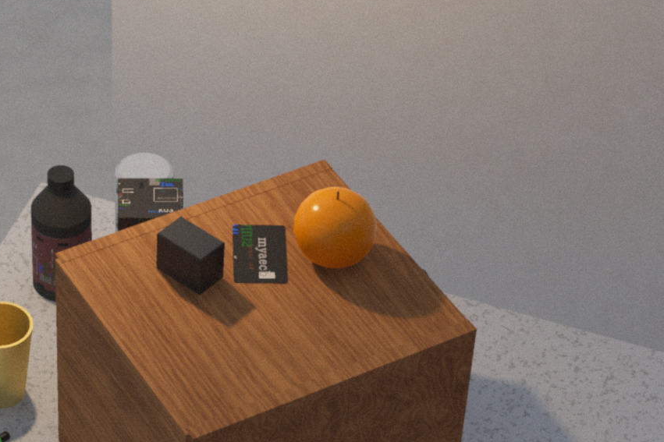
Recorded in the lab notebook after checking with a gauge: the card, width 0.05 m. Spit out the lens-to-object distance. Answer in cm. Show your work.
Actual span: about 5.0 cm (your figure)
Endpoints: (233, 254), (285, 254)
Span in pixels = 285 - 233 = 52 px
Focal length: about 2520 px
Depth = focal length * actual span / span in pixels = 2520 * 5.0 / 52 = 242.3 cm
